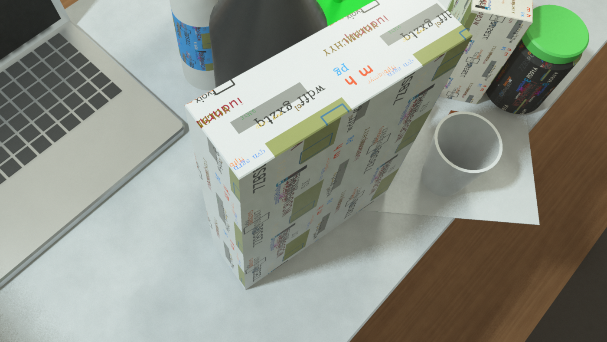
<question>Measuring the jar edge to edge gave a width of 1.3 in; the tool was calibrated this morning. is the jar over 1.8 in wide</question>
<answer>Nope</answer>
